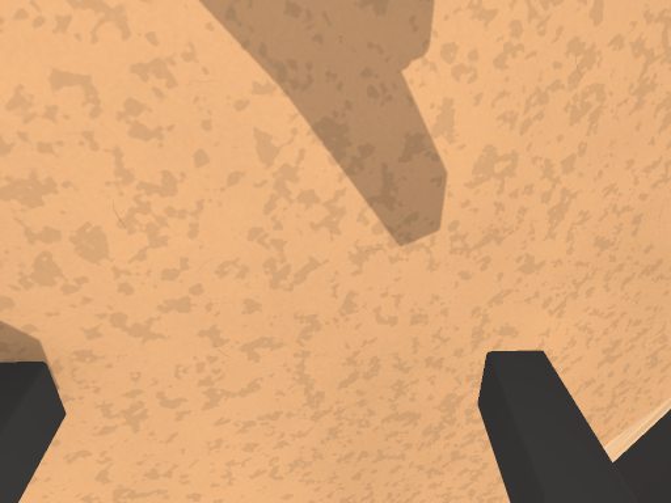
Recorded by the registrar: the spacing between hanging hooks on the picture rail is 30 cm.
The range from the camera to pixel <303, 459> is 12 cm.
